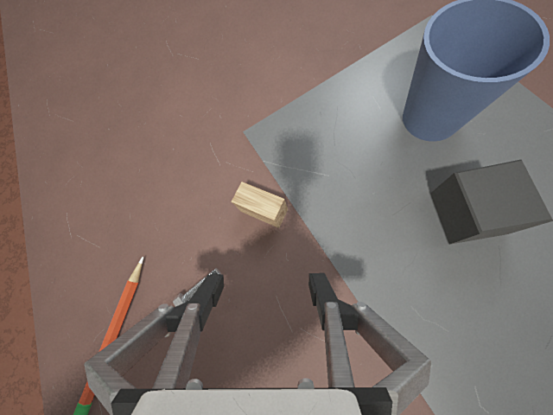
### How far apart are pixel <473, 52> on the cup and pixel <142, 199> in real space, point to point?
Around 30.6 centimetres, point to point.

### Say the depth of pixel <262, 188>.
Roughly 24.2 centimetres.

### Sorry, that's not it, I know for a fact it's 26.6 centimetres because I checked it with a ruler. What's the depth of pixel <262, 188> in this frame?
The camera is 26.6 centimetres from pixel <262, 188>.

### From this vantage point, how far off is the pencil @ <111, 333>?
23.5 centimetres.

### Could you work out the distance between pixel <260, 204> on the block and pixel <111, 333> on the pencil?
17.6 centimetres

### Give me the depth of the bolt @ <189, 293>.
The camera is 23.5 centimetres from the bolt @ <189, 293>.

